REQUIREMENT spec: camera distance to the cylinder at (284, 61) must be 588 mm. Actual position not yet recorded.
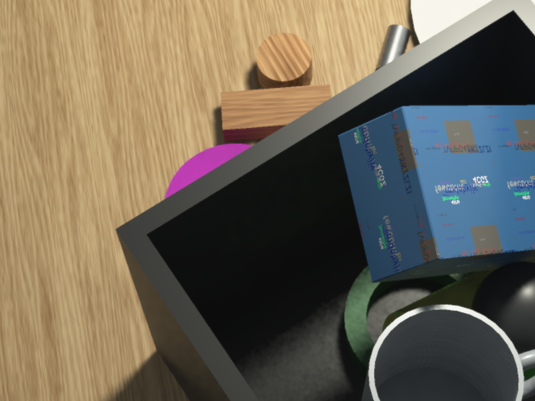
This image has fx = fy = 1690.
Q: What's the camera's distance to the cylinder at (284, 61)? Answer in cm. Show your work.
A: Real span ≈ 4.1 cm
Edges: (256, 62), (311, 57)
Span in pixels = sqrt((311 - 256)^2 + (62 - 57)^2) = 55 px
Distance = focal length * real span / span in pixels = 1690 * 4.1 / 55 = 126.0 cm
